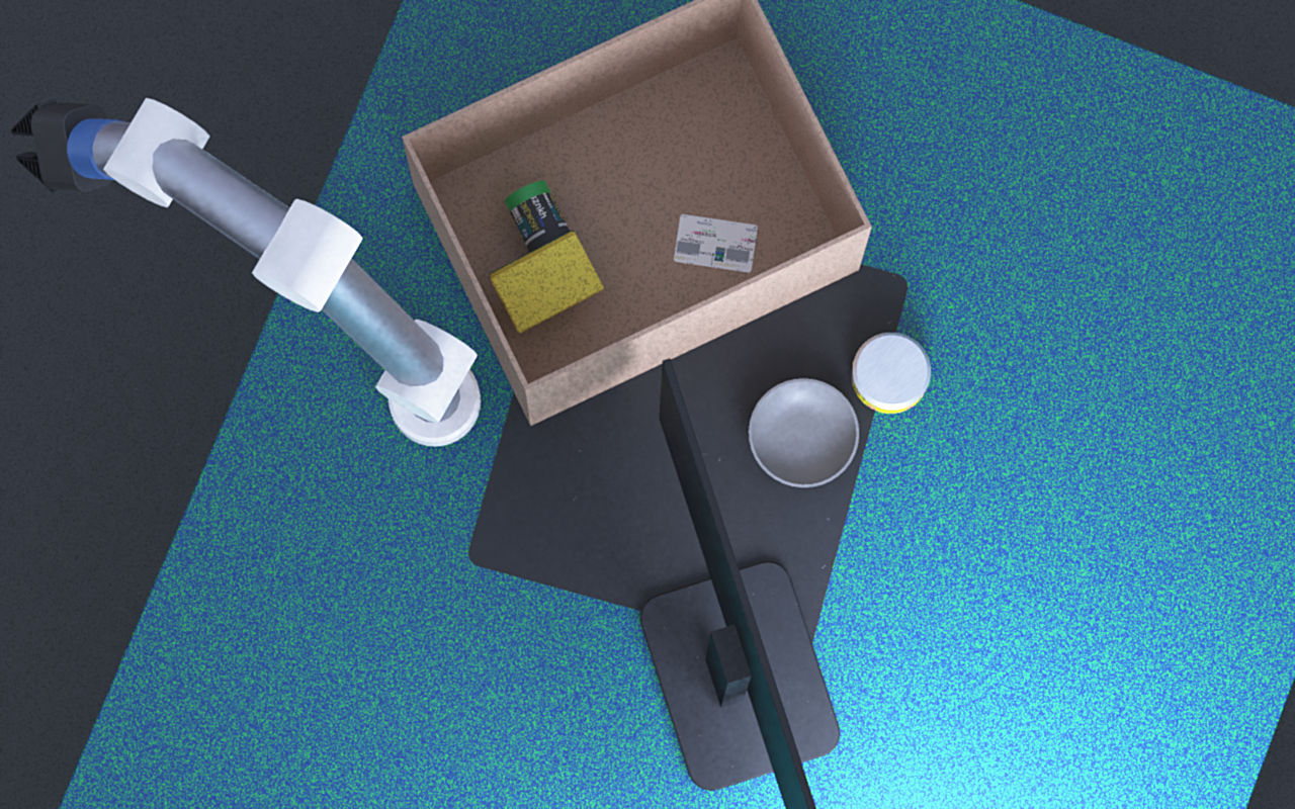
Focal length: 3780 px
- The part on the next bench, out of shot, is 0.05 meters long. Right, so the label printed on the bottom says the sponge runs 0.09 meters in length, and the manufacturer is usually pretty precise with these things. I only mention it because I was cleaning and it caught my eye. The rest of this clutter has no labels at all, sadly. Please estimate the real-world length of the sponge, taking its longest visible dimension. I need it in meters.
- 0.09 meters.
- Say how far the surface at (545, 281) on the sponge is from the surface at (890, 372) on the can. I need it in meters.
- I get 0.34 meters.
